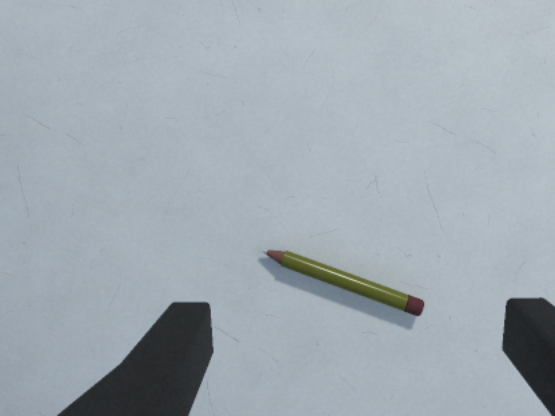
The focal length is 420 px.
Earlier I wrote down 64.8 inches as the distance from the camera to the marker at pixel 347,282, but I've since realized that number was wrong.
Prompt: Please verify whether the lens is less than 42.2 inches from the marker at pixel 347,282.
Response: Yes.

